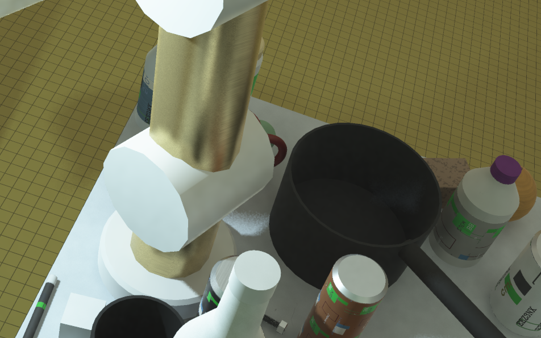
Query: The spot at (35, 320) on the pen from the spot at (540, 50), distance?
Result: 1.917 metres
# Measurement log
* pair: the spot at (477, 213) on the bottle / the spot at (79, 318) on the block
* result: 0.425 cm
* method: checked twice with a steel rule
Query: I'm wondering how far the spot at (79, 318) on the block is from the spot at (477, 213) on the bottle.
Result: It looks closer to 0.425 metres, so I'd double-check that 0.425 cm.
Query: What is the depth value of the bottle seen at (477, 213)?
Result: 0.915 metres
